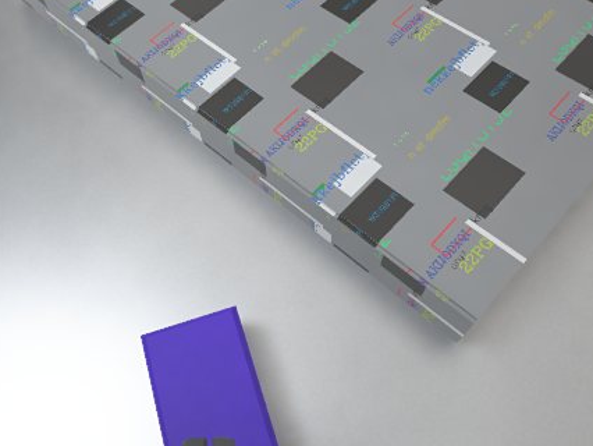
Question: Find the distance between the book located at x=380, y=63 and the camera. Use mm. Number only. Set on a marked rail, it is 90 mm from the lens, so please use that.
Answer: 90

